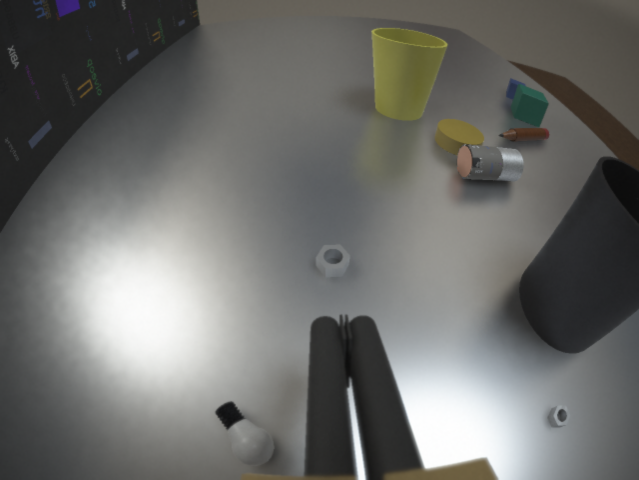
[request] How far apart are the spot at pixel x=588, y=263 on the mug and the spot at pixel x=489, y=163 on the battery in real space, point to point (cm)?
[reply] 15.2 cm
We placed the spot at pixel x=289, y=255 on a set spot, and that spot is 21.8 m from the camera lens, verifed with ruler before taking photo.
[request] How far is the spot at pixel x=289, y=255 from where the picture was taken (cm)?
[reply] 21.8 m can't be right. It looks like about 21.8 cm.
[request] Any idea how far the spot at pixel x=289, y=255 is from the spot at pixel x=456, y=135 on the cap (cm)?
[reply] 22.2 cm
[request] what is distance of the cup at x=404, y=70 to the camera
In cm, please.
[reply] 29.5 cm
